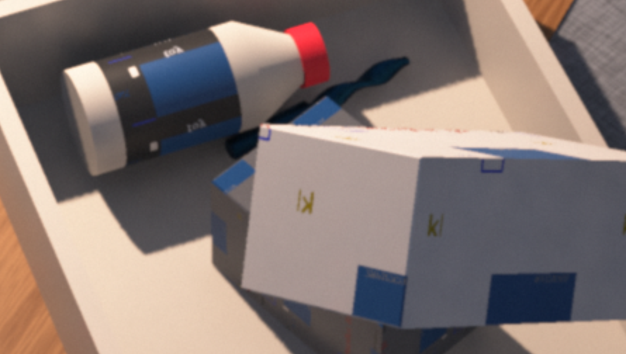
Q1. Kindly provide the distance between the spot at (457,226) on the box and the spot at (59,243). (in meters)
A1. 0.23 metres

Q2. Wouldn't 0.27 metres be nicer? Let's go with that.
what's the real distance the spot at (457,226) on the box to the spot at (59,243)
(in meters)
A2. 0.23 metres

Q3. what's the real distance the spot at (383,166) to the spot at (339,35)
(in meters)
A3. 0.34 metres

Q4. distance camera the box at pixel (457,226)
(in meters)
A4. 1.29 metres

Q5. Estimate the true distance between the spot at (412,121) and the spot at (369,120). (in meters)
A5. 0.02 metres

